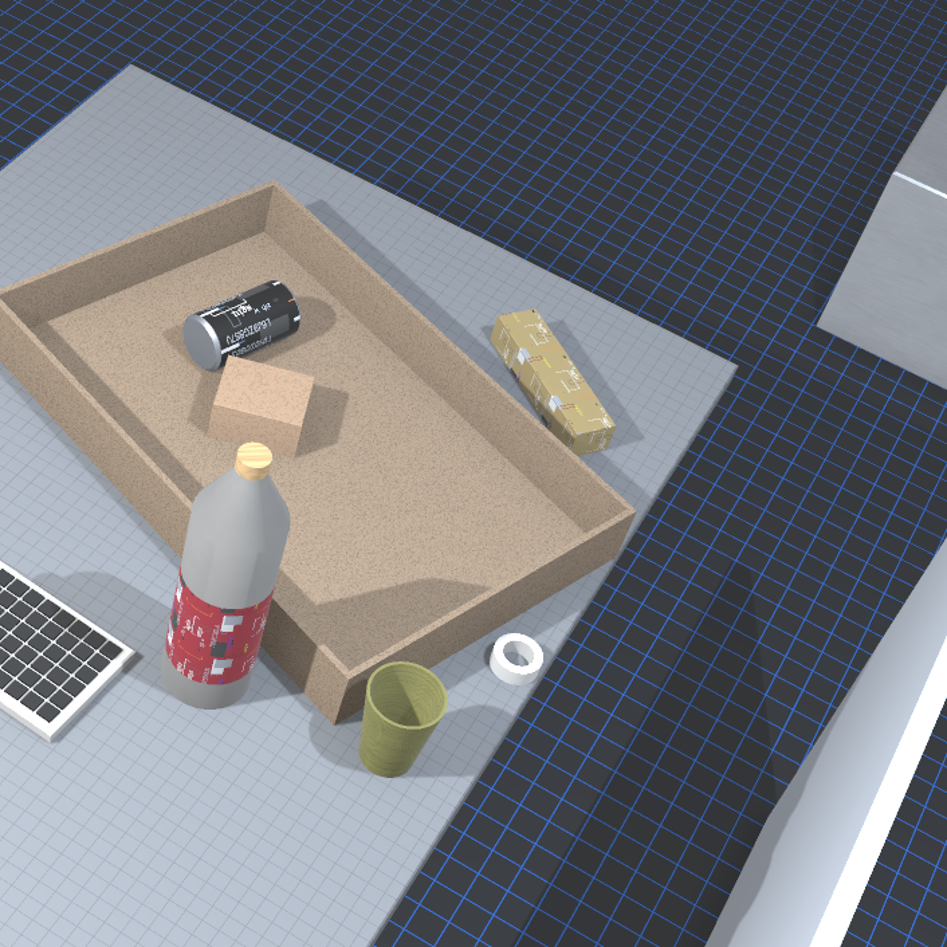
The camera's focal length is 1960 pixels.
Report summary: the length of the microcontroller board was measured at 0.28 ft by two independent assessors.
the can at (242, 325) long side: 0.4 ft
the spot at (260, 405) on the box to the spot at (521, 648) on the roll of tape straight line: 1.2 ft
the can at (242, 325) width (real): 0.2 ft
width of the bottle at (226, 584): 0.3 ft
